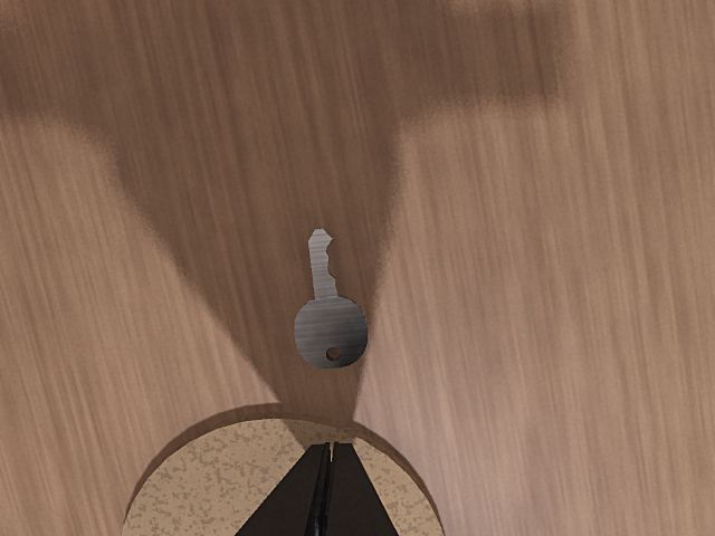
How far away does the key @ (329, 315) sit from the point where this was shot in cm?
The camera is 11.9 cm from the key @ (329, 315).

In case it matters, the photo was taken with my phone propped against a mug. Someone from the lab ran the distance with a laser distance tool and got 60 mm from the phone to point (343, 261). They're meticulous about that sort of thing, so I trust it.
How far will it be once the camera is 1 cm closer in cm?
It works out to 5 cm.

